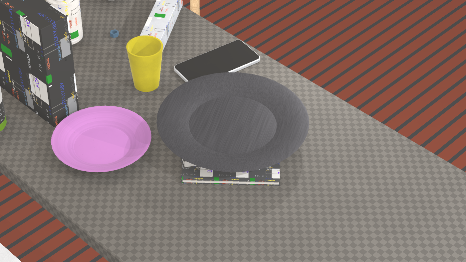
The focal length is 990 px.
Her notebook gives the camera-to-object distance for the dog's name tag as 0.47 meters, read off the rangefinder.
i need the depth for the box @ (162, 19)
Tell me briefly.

It's 1.97 meters away.

